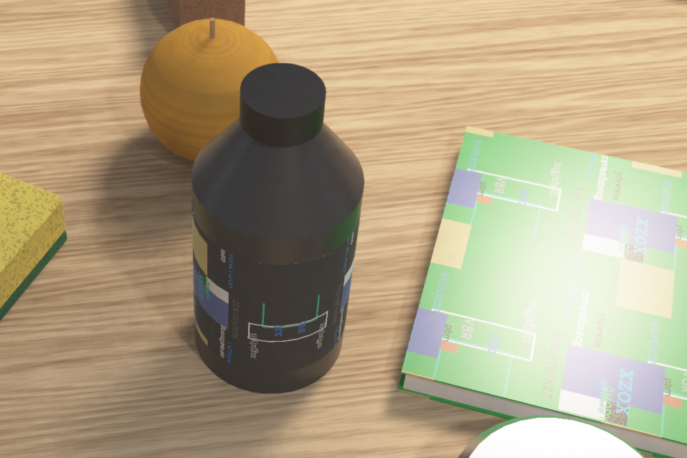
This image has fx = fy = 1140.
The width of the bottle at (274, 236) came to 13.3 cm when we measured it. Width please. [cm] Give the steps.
True size = 13.3 cm (as stated)
No estimate is needed, so the answer is 13.3 cm.
